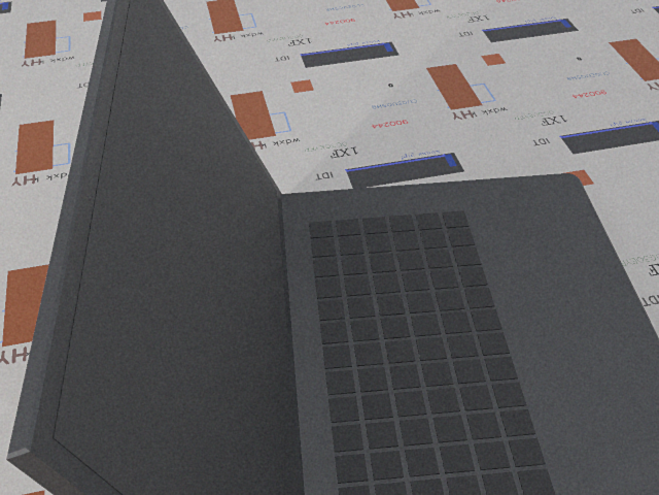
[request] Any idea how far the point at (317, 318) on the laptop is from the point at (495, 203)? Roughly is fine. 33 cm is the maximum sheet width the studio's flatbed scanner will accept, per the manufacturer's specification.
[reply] 17 cm.
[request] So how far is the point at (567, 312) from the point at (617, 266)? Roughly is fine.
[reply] 6 cm.
